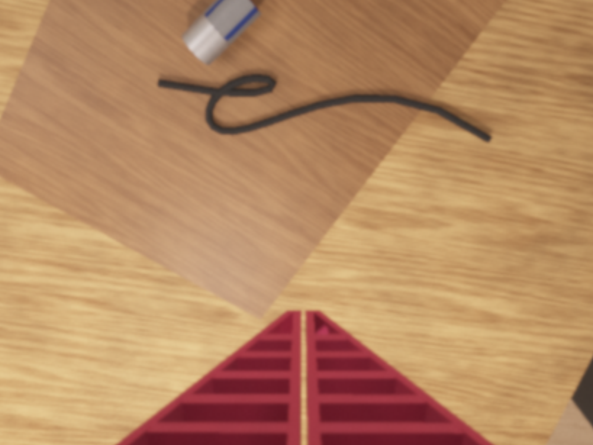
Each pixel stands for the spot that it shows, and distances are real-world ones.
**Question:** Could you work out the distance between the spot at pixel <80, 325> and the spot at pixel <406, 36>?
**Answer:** 368 millimetres

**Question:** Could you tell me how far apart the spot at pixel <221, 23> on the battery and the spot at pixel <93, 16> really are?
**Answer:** 95 millimetres

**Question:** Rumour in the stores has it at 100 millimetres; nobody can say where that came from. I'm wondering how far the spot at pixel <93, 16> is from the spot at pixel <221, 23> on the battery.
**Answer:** 95 millimetres

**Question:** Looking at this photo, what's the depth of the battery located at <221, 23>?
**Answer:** 306 millimetres

